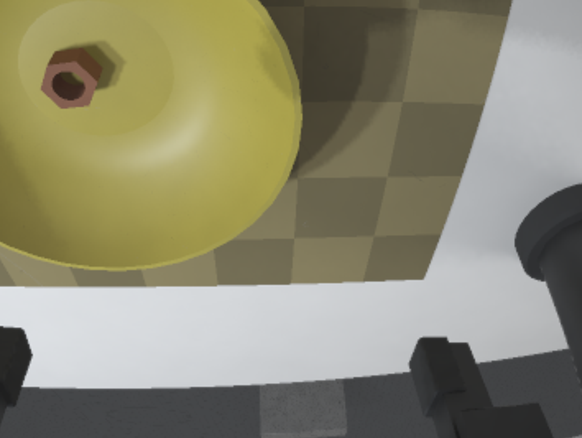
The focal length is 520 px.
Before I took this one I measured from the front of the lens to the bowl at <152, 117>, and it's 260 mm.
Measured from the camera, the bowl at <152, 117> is 260 mm away.
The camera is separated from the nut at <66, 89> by 234 mm.
